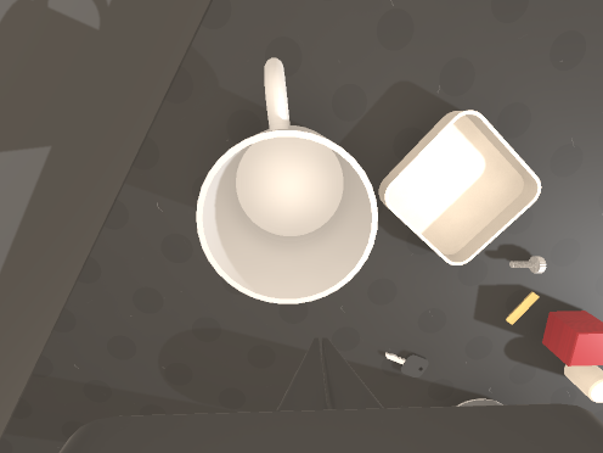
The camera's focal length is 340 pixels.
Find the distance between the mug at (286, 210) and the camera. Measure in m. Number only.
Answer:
0.269
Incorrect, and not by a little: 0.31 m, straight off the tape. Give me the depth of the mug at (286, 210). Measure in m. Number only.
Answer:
0.31
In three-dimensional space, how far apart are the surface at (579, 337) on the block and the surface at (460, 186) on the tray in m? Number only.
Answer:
0.185
